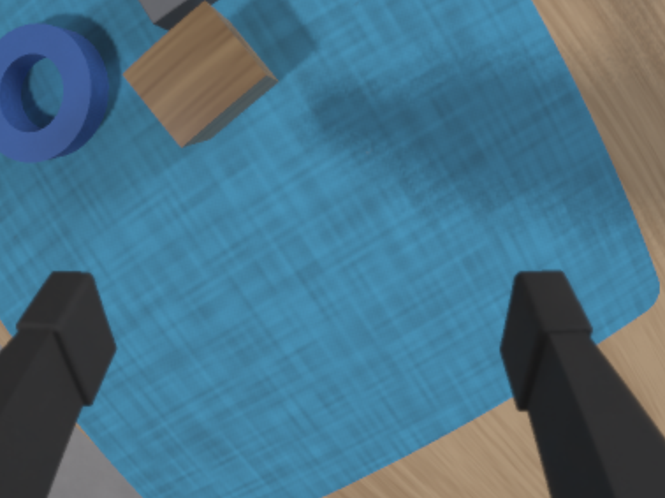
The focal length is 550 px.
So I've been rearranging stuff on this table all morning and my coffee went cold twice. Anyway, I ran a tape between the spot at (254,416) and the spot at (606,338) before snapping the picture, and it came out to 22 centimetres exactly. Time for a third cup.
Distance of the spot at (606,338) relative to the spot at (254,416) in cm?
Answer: 22 centimetres
